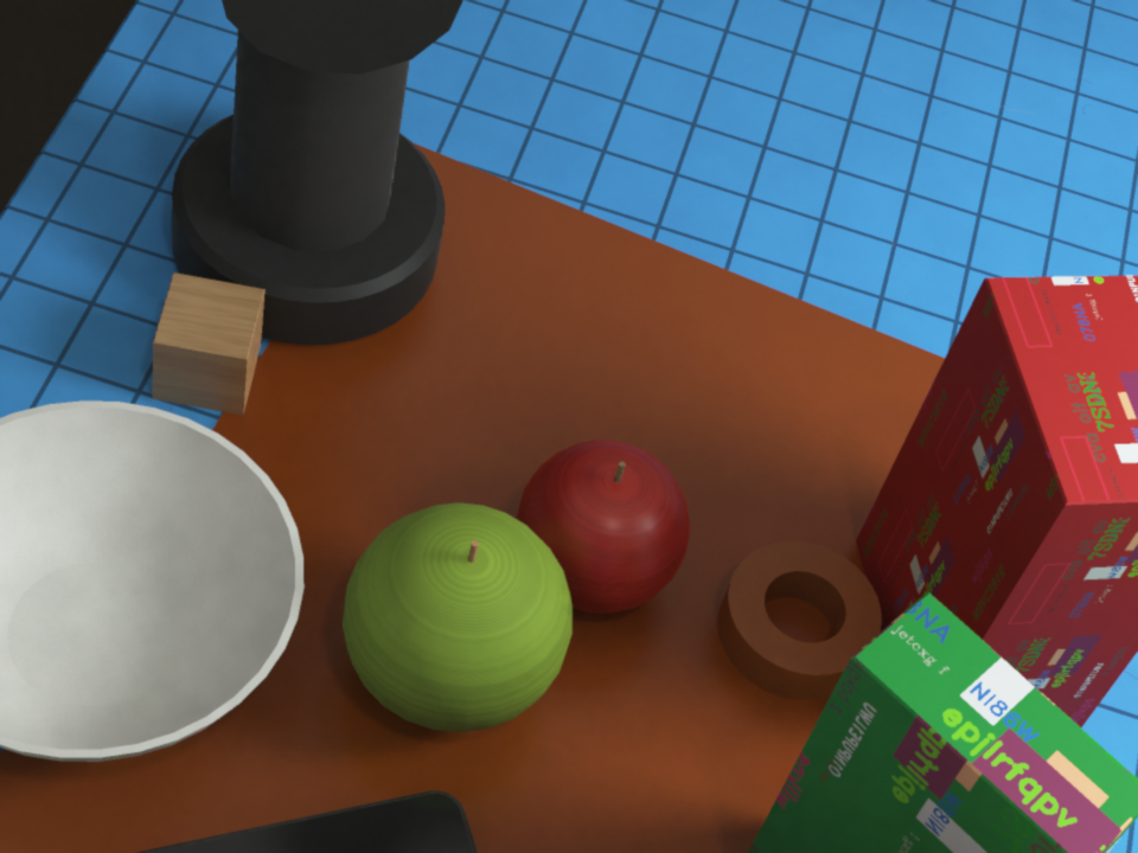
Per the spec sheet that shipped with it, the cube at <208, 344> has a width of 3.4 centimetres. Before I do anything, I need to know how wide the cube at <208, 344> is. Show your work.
True size ≈ 3.4 cm (from the question)
So the width is 3.4 cm.
